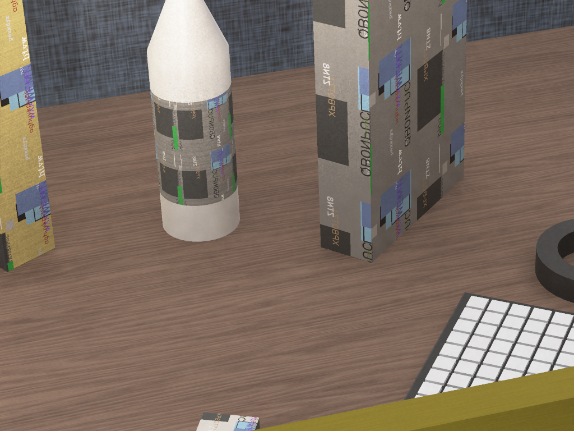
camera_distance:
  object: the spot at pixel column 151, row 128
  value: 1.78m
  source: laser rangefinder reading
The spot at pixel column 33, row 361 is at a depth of 1.42m.
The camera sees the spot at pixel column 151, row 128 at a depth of 1.78m.
